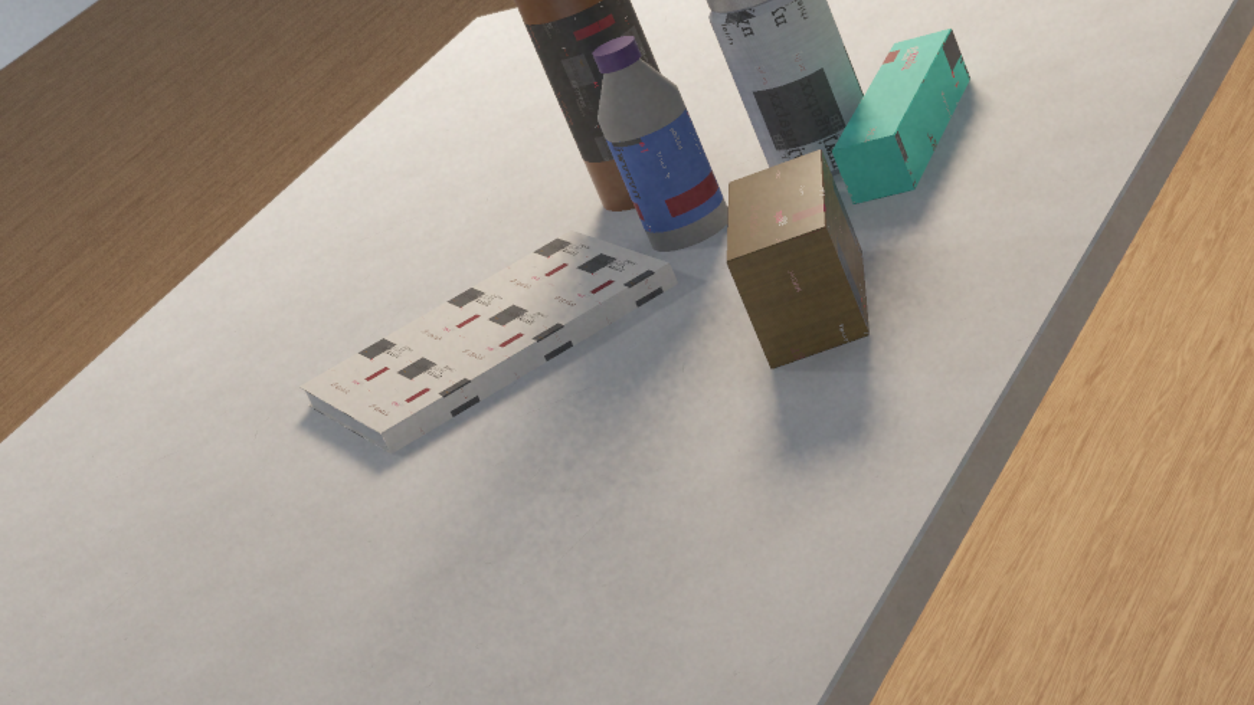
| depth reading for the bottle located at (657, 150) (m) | 1.84 |
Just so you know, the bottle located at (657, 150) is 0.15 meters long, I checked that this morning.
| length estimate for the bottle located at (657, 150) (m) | 0.15 |
